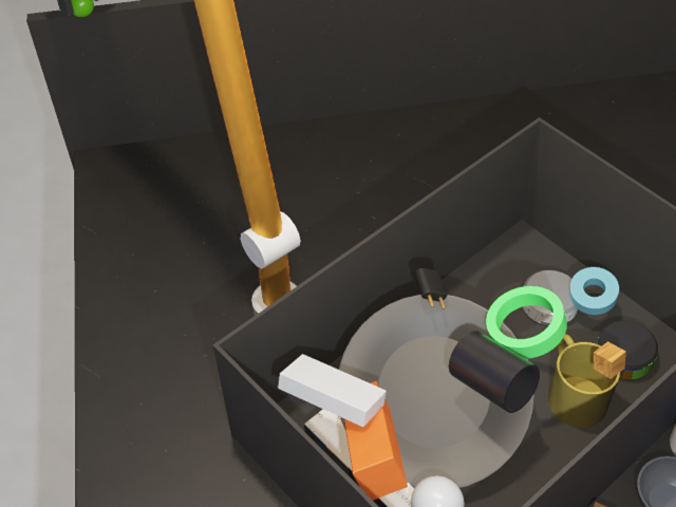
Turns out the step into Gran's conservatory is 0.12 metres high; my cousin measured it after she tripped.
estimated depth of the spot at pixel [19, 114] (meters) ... 2.8
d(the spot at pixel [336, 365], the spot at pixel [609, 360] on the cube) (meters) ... 0.4
